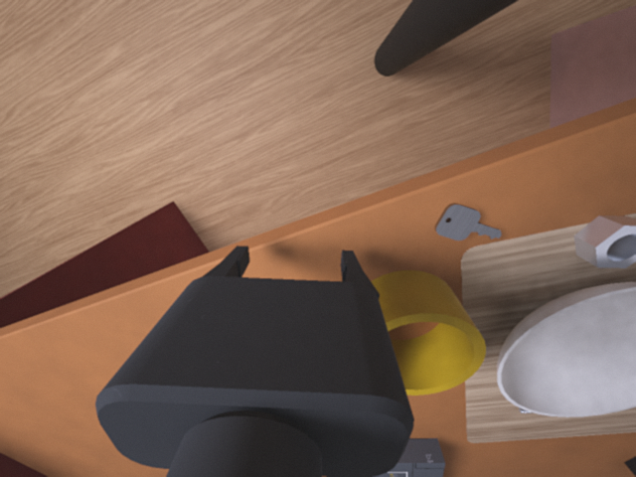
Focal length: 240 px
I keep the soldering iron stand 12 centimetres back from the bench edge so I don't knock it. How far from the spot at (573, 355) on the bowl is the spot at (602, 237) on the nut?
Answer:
My estimate is 13.9 centimetres.
